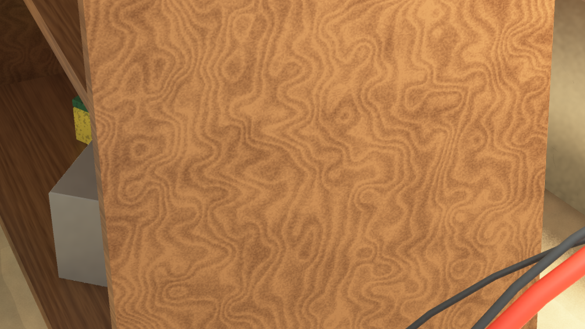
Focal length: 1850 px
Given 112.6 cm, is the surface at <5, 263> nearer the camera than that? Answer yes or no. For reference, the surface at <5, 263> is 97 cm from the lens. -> yes
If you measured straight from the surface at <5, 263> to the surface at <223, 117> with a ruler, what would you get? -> roughly 29.6 cm
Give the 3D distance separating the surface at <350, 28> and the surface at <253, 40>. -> roughly 4 cm
